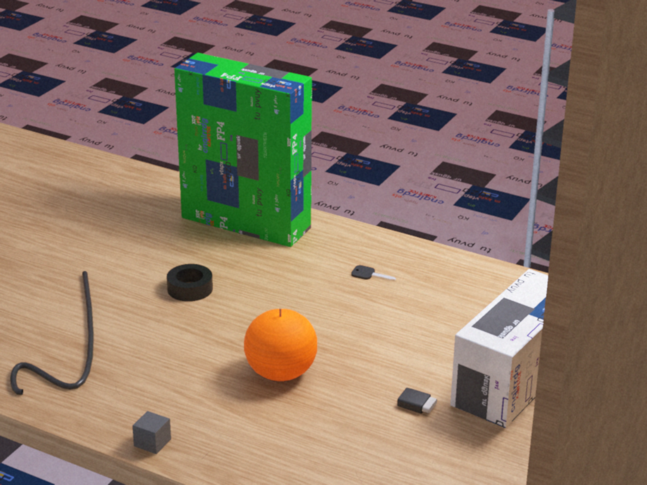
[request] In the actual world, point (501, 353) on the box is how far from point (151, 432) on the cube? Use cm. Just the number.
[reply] 36
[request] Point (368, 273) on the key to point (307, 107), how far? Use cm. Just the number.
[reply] 21
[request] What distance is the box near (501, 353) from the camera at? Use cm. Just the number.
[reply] 142
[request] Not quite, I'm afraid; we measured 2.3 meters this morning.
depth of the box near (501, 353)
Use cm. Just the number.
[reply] 230
